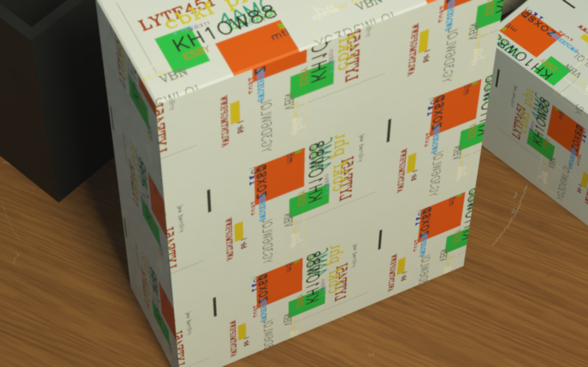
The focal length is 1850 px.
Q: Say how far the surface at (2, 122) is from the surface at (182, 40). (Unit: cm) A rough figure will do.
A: 22 cm
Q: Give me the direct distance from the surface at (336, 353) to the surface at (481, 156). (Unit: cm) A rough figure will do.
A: 13 cm
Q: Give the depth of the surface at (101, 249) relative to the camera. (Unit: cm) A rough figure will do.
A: 86 cm
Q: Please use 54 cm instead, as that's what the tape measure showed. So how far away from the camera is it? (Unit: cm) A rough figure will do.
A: 54 cm
